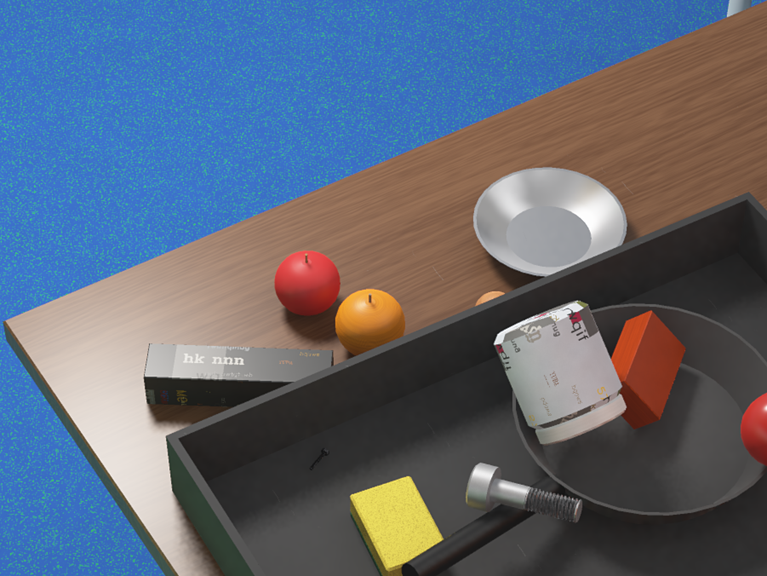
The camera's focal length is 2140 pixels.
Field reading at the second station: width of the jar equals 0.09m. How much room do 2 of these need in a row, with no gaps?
0.18m

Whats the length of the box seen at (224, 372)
0.14m

